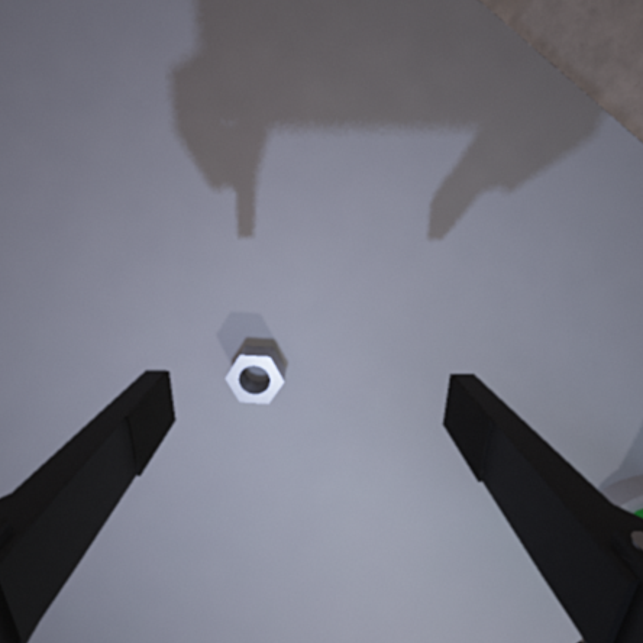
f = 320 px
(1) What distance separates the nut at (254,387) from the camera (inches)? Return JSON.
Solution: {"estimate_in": 10.1}
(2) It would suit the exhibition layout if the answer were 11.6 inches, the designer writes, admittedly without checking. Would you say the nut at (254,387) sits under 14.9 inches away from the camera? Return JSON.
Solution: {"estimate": true}
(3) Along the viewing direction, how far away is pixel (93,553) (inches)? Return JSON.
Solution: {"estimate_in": 12.5}
